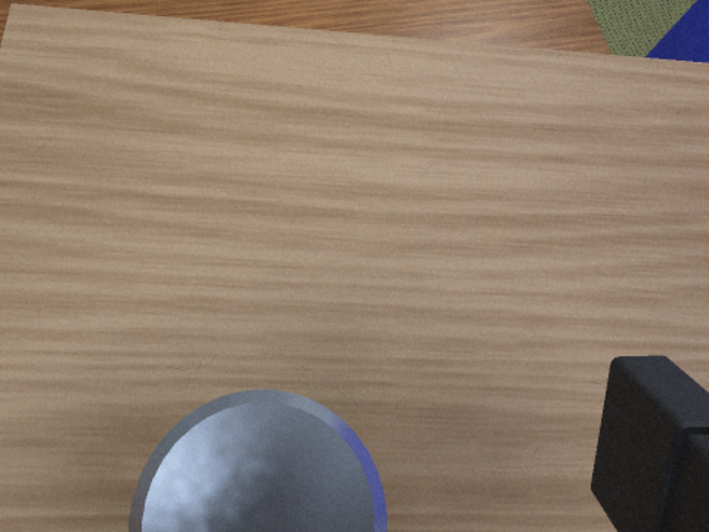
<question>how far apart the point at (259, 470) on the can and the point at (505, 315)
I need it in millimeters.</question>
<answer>roughly 189 mm</answer>
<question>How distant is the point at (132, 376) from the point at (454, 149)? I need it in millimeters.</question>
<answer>roughly 208 mm</answer>
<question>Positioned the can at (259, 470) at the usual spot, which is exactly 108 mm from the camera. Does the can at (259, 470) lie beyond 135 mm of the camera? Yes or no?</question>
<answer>no</answer>
